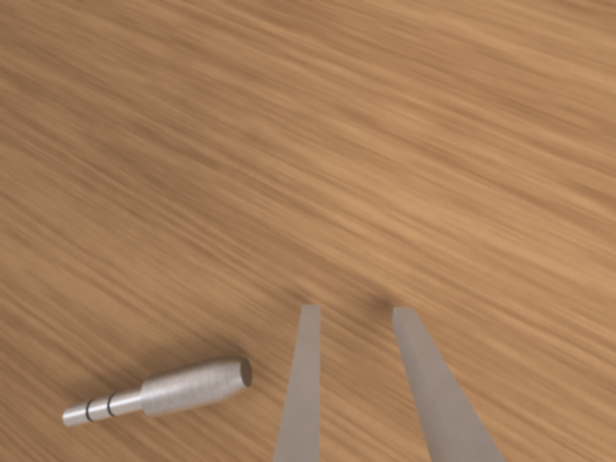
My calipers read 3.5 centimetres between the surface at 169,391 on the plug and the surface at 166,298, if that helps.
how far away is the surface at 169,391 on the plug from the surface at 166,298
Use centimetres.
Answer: The stated value is 3.5 centimetres.
